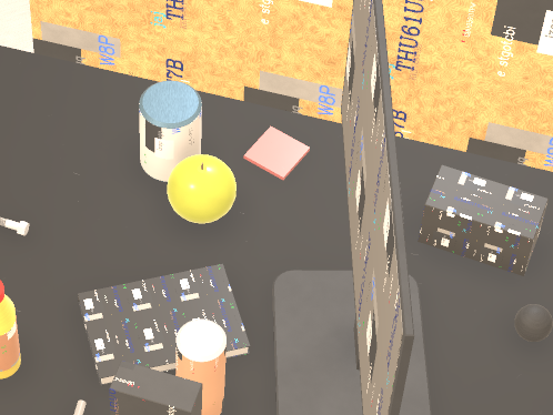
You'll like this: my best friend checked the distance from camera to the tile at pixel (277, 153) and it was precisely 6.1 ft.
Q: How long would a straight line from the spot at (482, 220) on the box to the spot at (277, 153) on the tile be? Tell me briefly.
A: Straight line: 0.8 ft.
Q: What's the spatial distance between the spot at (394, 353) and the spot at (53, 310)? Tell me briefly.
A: 1.6 ft
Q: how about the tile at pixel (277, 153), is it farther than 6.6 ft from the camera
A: no
